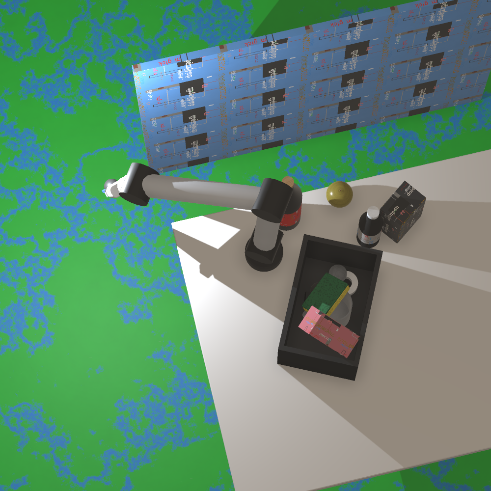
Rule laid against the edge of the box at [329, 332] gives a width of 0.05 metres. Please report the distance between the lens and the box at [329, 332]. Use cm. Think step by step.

Physical span = 5.0 cm (as stated)
Endpoints: (322, 342), (336, 321)
Apparent span = √((336 − 322)² + (342 − 321)²) = 25 px
Focal length ≈ 2010 px
Depth = focal length × physical span ÷ apparent span = 2010 × 5.0 ÷ 25 = 402.0 cm
